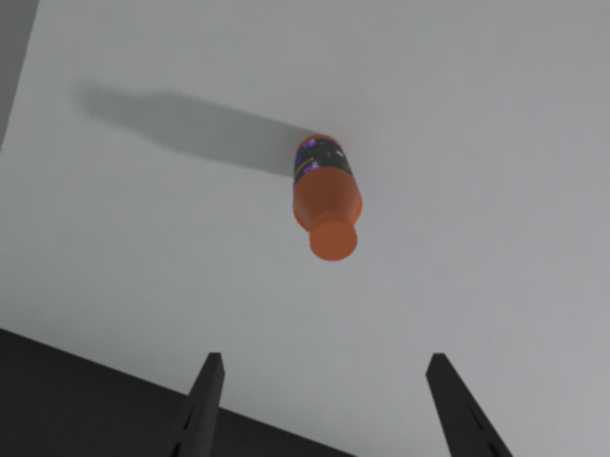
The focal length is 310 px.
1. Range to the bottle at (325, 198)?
20.8 cm
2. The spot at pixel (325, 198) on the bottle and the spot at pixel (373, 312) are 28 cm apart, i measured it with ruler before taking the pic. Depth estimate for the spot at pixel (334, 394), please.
53.6 cm
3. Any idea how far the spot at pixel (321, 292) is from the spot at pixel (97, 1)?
36.2 cm
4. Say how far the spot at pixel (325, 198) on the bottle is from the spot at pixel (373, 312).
28 cm
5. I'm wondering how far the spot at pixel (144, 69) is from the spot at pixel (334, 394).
53.4 cm
